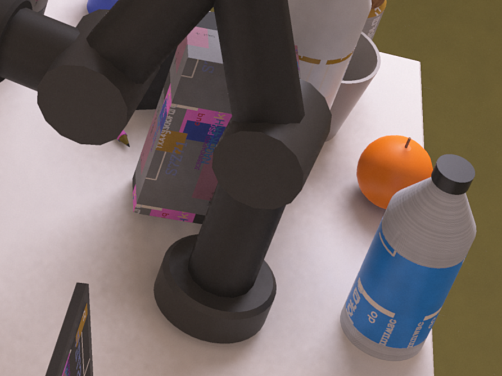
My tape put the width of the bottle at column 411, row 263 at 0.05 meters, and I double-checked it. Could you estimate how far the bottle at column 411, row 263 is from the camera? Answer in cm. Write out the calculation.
Actual size ≈ 5.0 cm, as given
Endpoints: (373, 236), (456, 275)
Apparent size = √((456 − 373)² + (275 − 236)²) = 92 px
Focal length ≈ 2550 px
Depth = focal length × actual size ÷ apparent size = 2550 × 5.0 ÷ 92 = 138.6 cm
